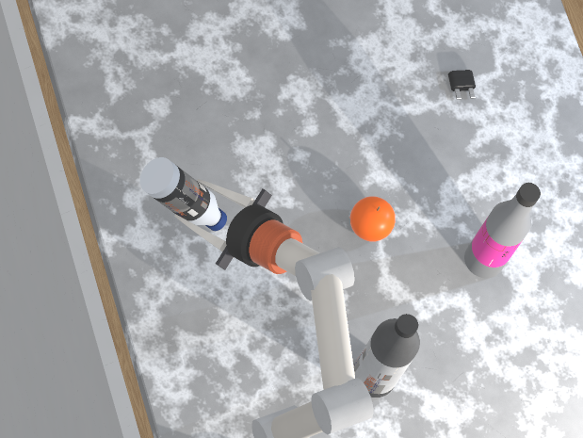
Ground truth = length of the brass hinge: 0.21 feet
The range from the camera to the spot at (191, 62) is 11.9 feet.
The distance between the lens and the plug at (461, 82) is 12.1 feet.
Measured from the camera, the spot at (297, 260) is 10.3 feet away.
